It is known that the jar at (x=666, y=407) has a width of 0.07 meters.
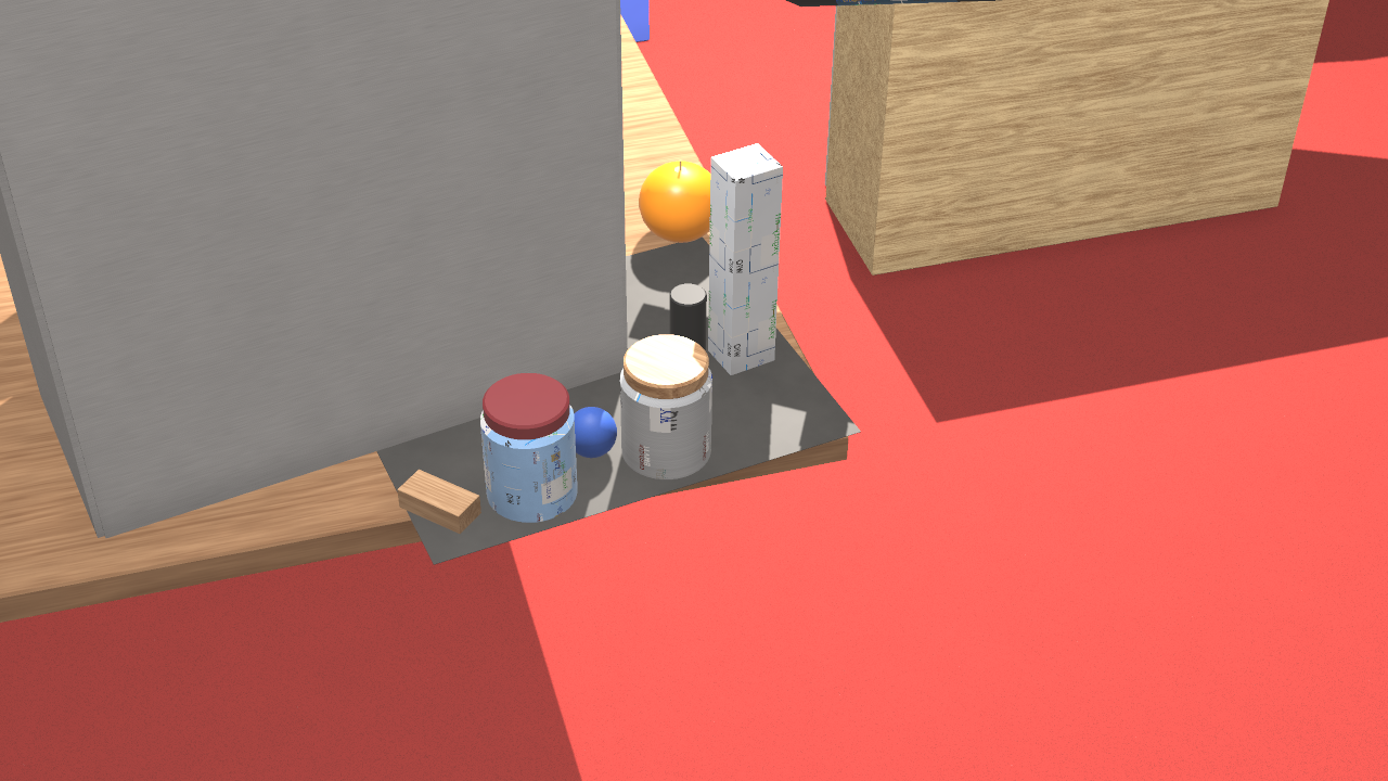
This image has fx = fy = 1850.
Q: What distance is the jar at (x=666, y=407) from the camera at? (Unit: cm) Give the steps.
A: Real size ≈ 7.0 cm (from the question)
Edges: (620, 407), (711, 407)
Size in the image = 711 - 620 = 91 px
Depth = focal length · real size / size in the image = 1850 · 7.0 / 91 = 142.3 cm
